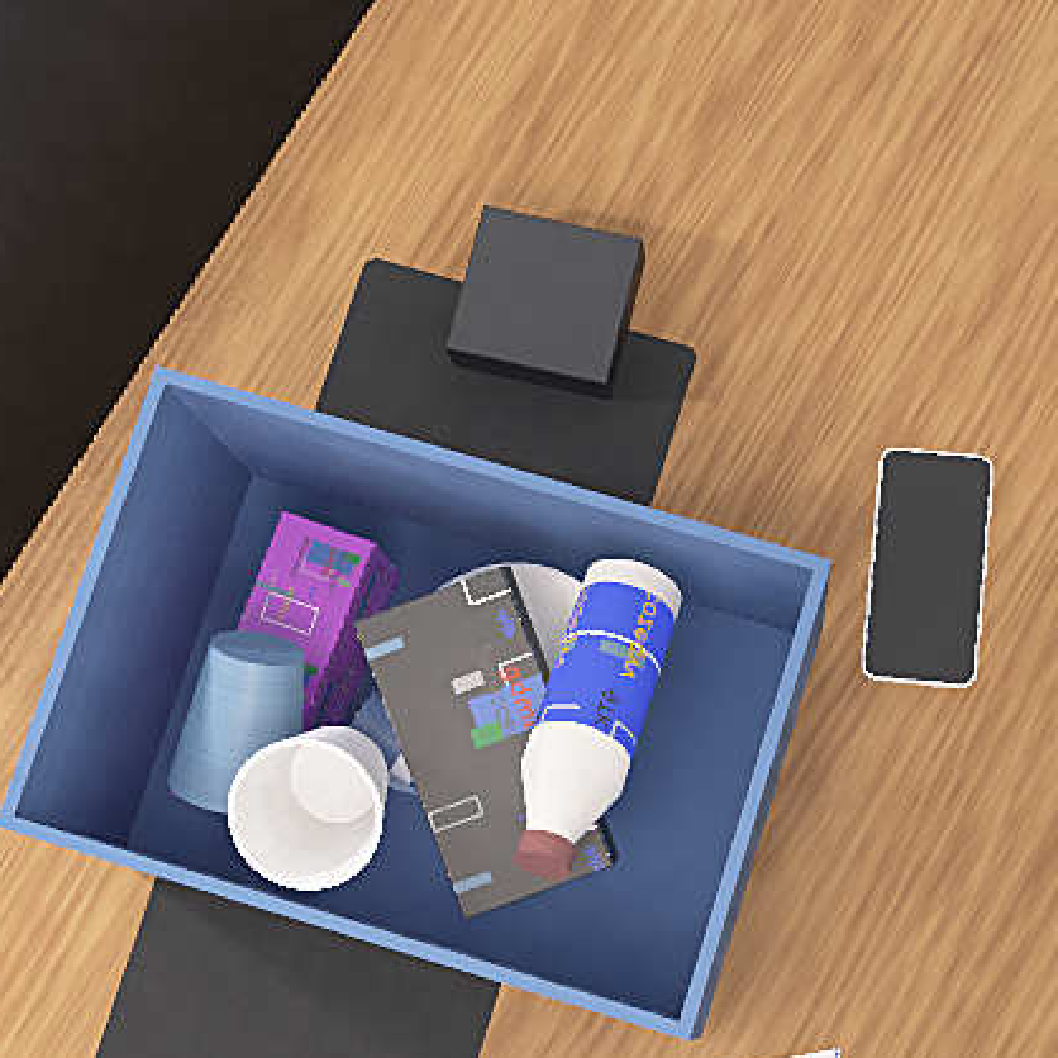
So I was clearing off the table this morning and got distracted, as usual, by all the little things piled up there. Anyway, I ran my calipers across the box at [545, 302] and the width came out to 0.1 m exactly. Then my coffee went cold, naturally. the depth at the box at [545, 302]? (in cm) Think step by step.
Actual size ≈ 10.0 cm (as stated)
Edges: (463, 283), (628, 320)
Size in pixels = sqrt((628 - 463)^2 + (320 - 283)^2) = 169 px
Focal length ≈ 2330 px
Depth = focal length * actual size / size in pixels = 2330 * 10.0 / 169 = 137.9 cm
